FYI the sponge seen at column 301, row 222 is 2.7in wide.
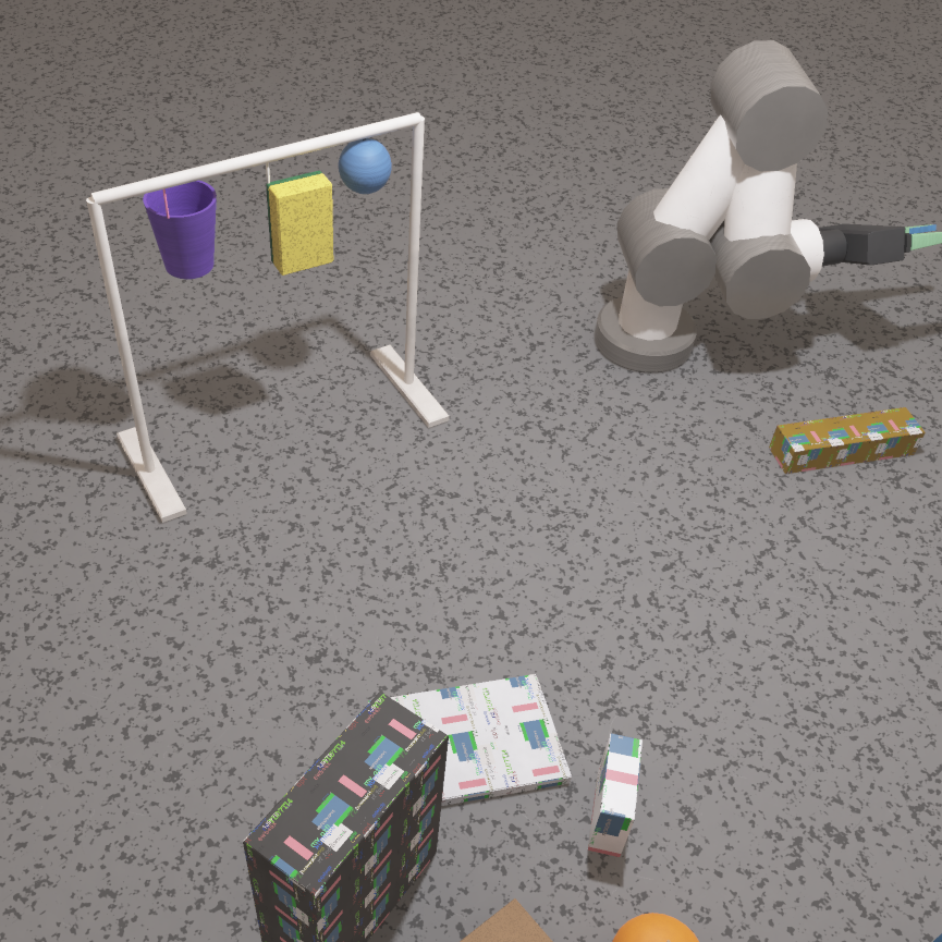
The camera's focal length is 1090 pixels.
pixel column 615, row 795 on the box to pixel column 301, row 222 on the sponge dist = 25.8in
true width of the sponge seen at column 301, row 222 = 2.7in
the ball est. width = 2.2in
